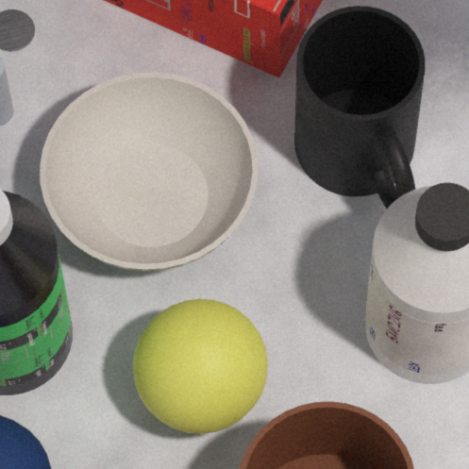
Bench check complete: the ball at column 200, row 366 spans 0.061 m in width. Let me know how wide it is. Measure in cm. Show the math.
Real span = 6.1 cm (as stated)
So the width is 6.1 cm.
